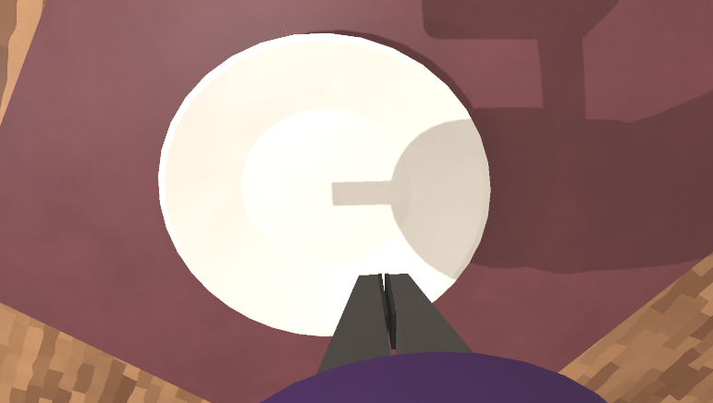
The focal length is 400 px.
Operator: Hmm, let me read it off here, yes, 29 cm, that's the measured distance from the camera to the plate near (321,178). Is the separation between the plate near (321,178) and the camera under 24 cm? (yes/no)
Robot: No
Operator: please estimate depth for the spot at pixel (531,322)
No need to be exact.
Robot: ~35 cm
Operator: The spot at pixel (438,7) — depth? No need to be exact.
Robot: ~25 cm
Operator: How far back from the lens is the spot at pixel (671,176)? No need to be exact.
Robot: ~30 cm
